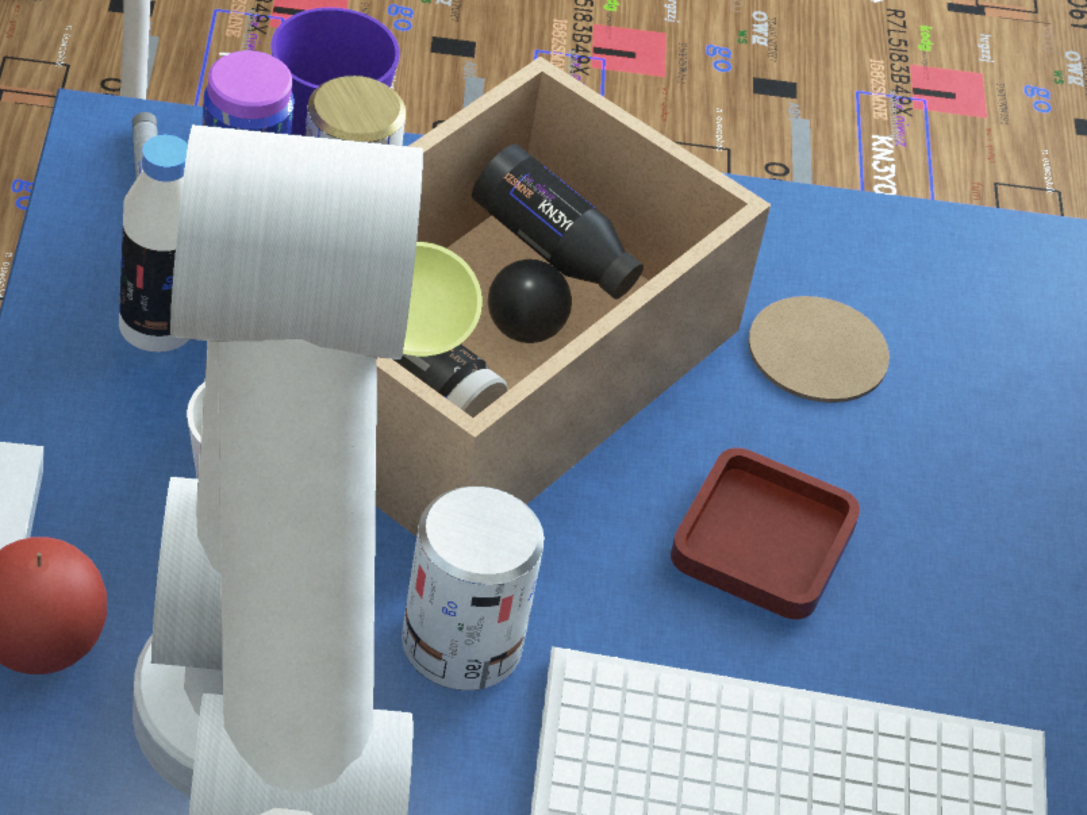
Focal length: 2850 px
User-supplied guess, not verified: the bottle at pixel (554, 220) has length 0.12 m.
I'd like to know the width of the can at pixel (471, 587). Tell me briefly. Somewhere near 0.07 m.
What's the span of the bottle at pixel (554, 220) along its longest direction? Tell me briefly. Around 0.13 m, longest side.
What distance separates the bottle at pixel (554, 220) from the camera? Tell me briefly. About 1.89 m.
